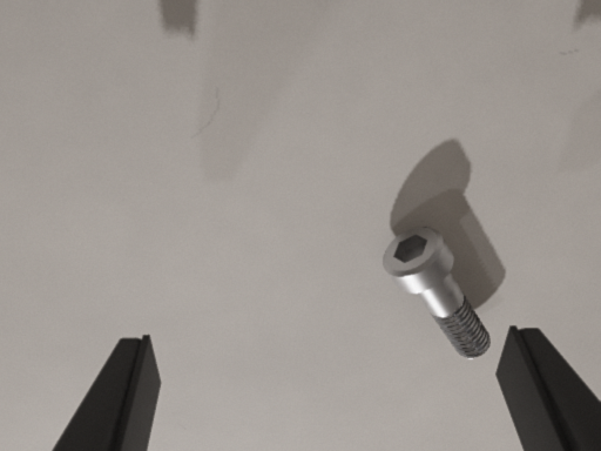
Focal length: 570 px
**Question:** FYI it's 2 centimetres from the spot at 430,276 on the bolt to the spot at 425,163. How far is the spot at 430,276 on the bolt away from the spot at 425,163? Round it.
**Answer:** 2 centimetres

